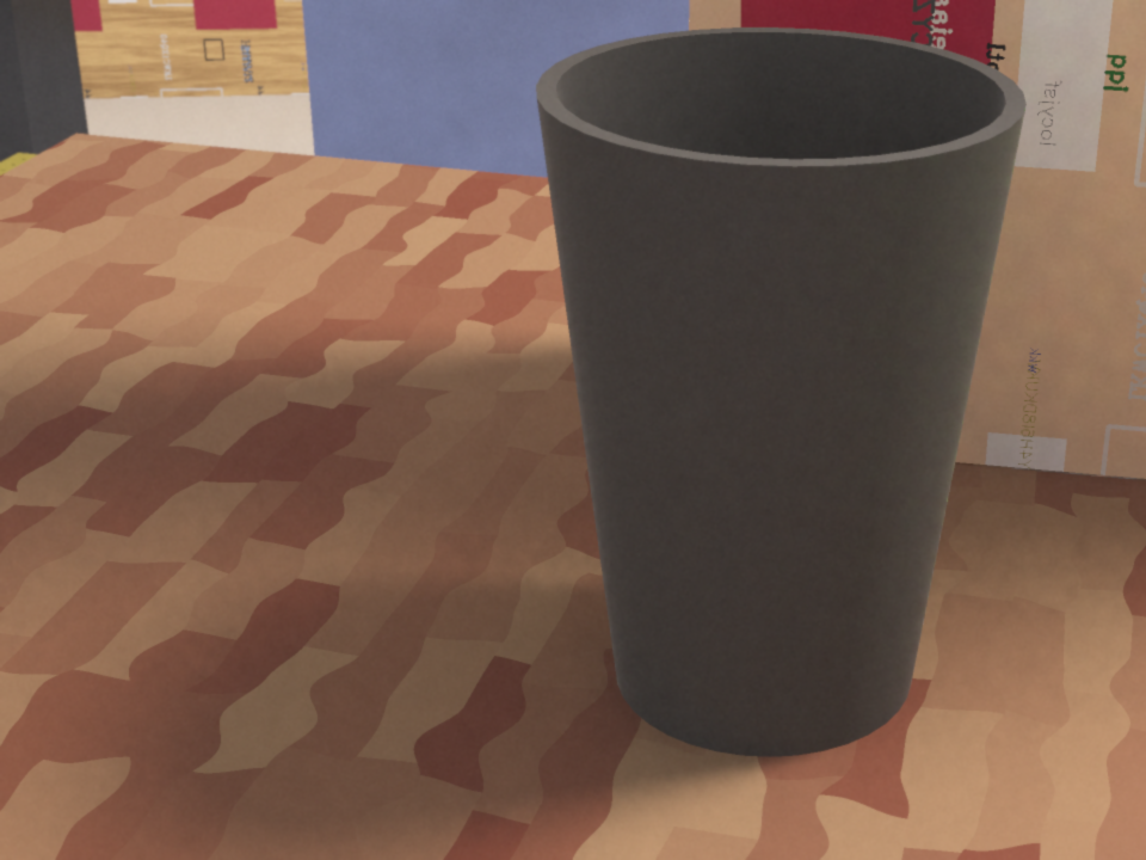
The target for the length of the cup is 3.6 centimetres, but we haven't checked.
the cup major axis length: 11.8 centimetres
